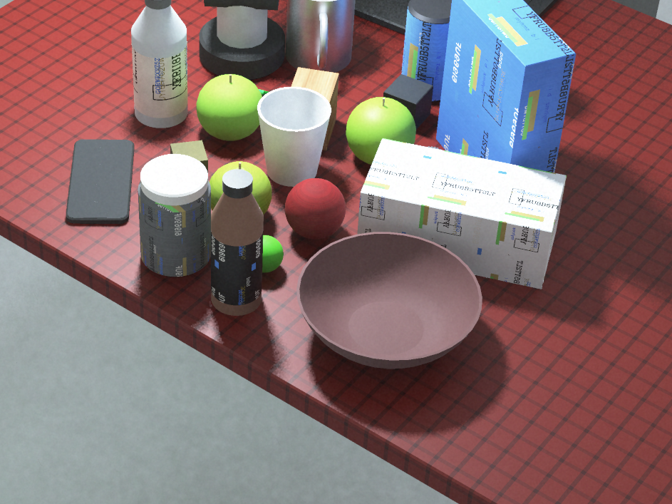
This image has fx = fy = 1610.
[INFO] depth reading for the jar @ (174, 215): 1.65 meters
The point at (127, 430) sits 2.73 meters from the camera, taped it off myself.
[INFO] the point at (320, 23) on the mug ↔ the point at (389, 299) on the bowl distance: 0.4 meters
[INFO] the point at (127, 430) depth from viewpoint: 2.73 meters
